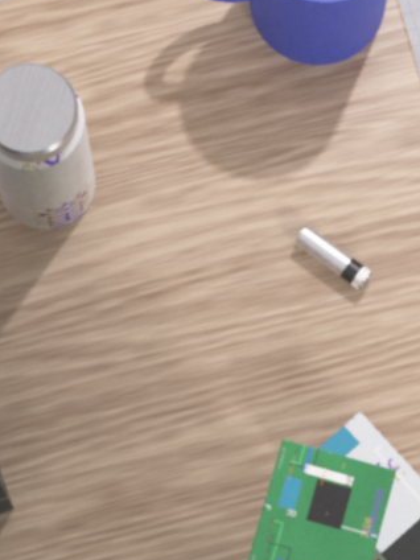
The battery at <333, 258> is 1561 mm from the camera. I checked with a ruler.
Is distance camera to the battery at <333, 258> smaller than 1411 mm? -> no
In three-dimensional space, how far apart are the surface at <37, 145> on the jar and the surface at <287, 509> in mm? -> 363
